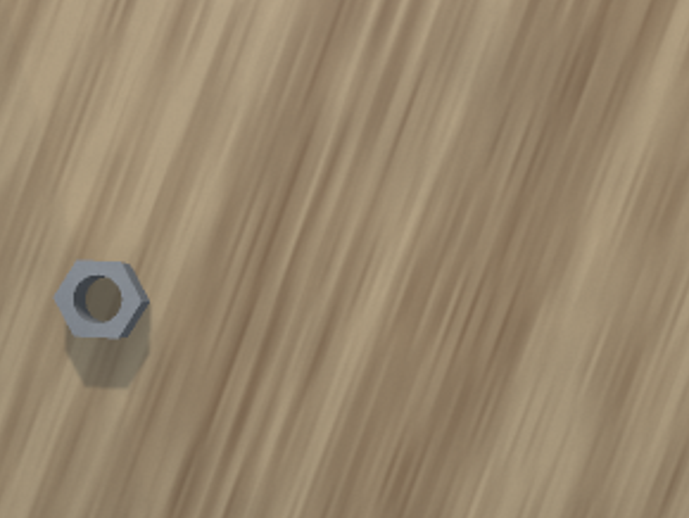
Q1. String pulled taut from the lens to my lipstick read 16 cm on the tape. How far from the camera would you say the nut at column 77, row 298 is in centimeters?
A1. 17.7 cm.

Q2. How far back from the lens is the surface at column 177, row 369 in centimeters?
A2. 18.4 cm.

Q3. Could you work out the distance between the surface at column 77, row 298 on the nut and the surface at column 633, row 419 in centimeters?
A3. 15.1 cm.

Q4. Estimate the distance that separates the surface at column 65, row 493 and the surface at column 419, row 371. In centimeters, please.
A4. 10 cm.

